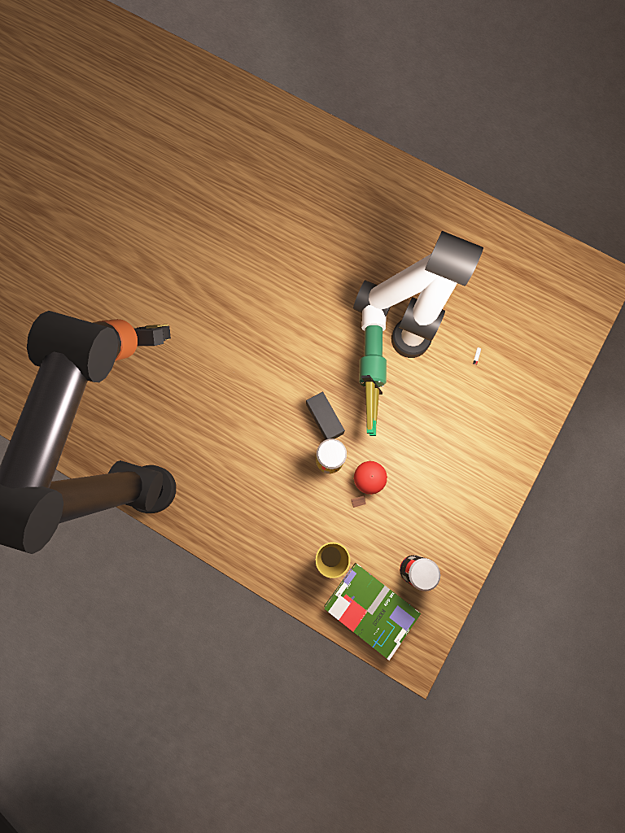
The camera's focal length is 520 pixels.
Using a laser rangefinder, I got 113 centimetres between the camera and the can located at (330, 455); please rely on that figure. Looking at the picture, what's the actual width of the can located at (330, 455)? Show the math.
Depth ~ 113.0 cm, as given
Opposite edges: (316, 455), (346, 455)
Span in pixels = 346 - 316 = 30 px
Physical span = depth * span in pixels / focal length = 113.0 * 30 / 520 = 6.5 cm
